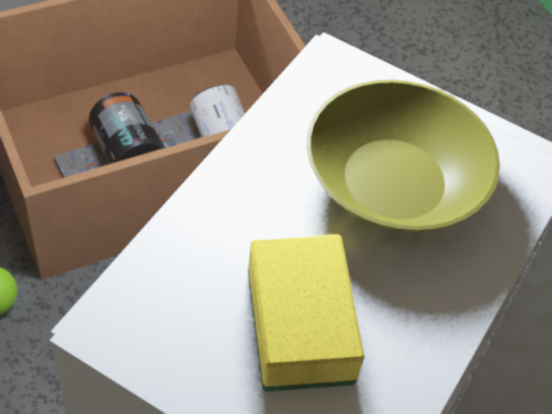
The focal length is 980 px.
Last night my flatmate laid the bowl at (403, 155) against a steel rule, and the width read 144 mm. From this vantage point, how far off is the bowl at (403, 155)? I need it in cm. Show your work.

True size = 14.4 cm (given)
Edges: (307, 155), (498, 155)
Apparent size = 498 - 307 = 191 px
Distance from the camera = focal length * true size / apparent size = 980 * 14.4 / 191 = 73.9 cm
